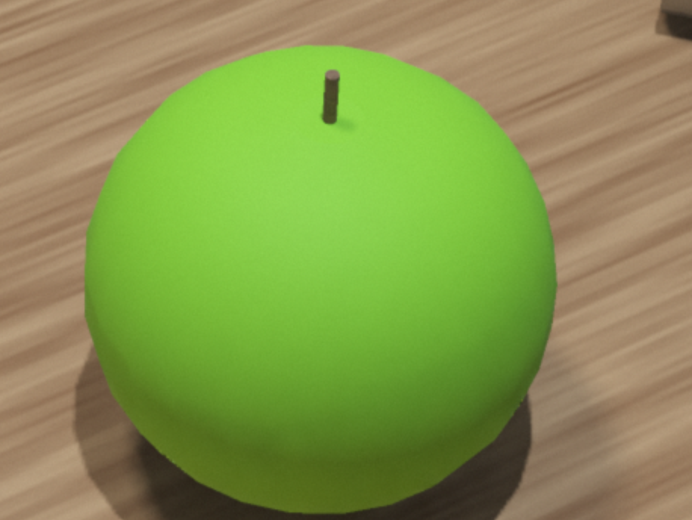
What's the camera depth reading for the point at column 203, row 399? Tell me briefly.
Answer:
Approximately 62.9 cm.
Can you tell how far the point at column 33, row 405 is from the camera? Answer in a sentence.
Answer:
It's about 68.6 cm away.
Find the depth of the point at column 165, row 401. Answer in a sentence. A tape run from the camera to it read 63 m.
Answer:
It looks closer to 63.4 cm, so I'd double-check that 63 m.
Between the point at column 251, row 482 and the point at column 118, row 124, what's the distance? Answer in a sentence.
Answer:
It's about 12.1 cm.
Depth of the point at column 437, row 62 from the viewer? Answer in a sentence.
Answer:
The camera is 75.6 cm from the point at column 437, row 62.
